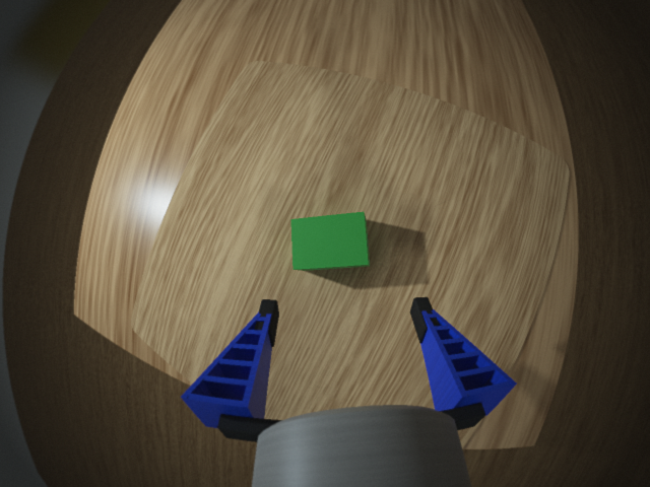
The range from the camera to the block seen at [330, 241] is 17.8 cm.
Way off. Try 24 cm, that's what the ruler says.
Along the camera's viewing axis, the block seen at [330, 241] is 24 cm out.
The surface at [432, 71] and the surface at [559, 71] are 178.3 cm apart.
